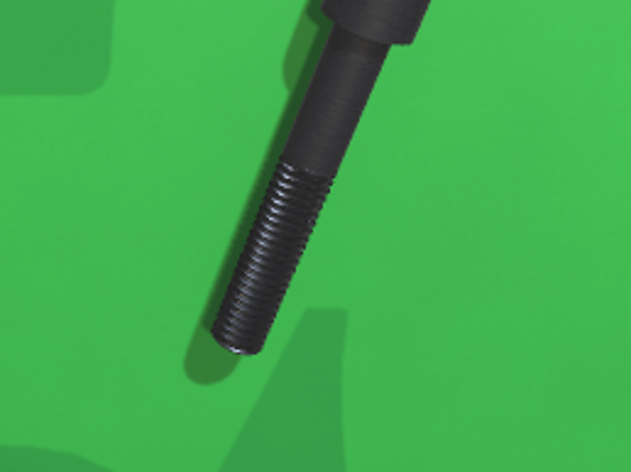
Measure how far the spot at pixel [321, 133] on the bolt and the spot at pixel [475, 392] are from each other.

about 5.3 cm

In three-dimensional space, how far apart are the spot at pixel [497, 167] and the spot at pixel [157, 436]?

about 6.5 cm

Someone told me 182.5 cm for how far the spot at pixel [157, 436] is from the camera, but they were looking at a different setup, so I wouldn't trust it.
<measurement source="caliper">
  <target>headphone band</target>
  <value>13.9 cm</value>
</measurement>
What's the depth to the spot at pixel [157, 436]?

about 21 cm

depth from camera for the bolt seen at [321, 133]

about 17.7 cm

